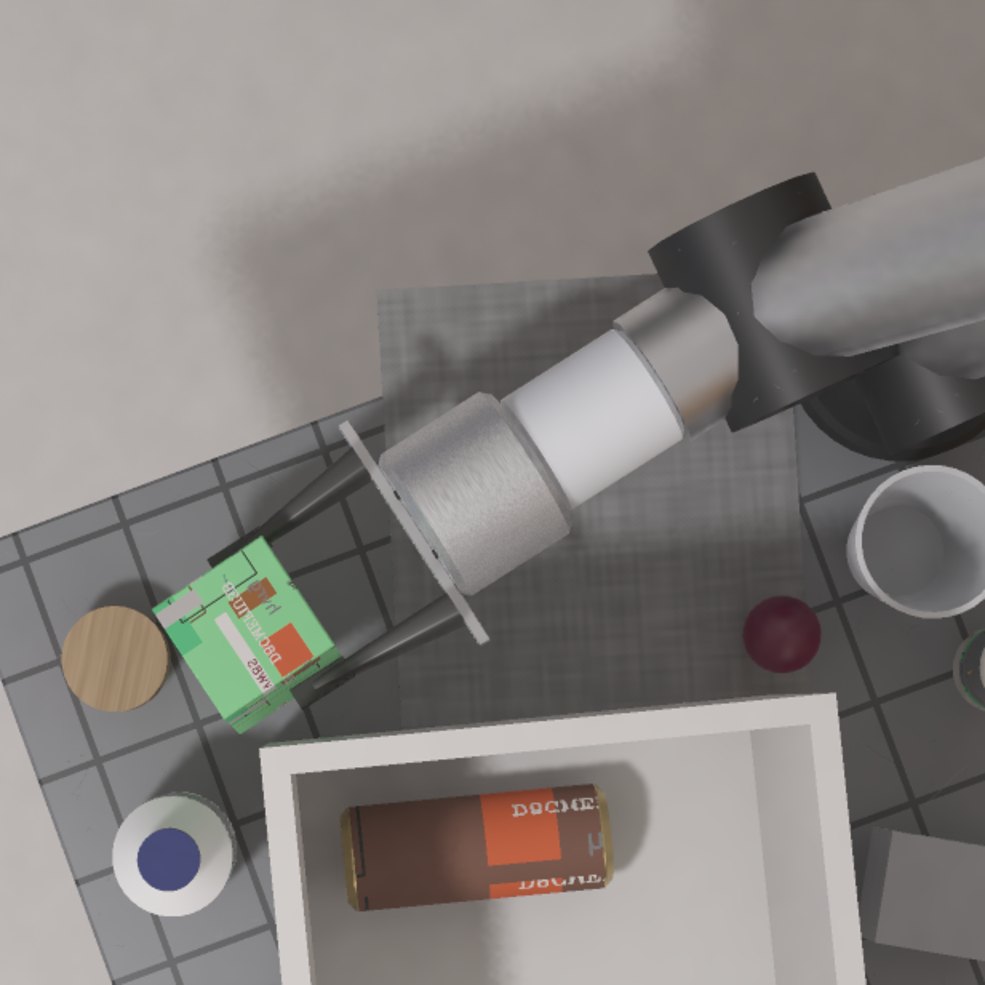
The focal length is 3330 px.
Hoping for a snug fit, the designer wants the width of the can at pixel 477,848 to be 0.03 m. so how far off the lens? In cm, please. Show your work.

Physical size ~ 5.3 cm
Edges: (472, 795), (482, 900)
Size in pixels = sqrt((482 - 472)**2 + (900 - 795)**2) = 105 px
Depth = focal length * physical size / size in pixels = 3330 * 5.3 / 105 = 168.1 cm
